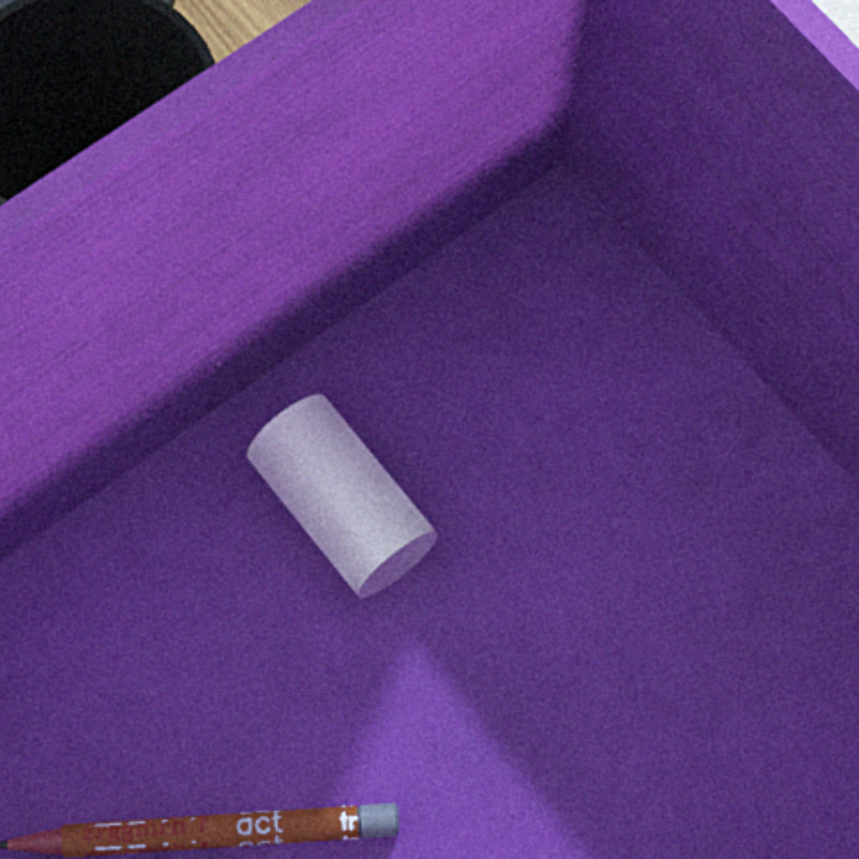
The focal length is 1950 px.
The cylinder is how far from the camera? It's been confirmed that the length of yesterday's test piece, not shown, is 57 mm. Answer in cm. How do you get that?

Actual size ≈ 5.9 cm
Endpoints: (279, 416), (404, 573)
Size in pixels = √((404 - 279)² + (573 - 416)²) = 201 px
Distance from the camera = focal length × actual size / size in pixels = 1950 × 5.9 / 201 = 57.2 cm
